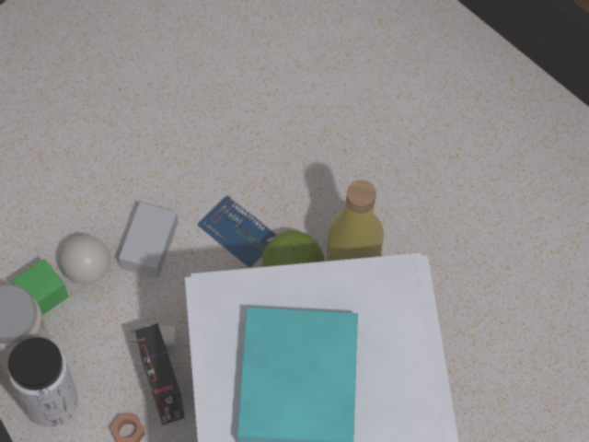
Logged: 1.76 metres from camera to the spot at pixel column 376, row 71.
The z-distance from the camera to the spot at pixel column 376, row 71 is 1.76 metres.
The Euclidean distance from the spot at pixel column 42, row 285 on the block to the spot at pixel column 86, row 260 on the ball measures 0.06 metres.
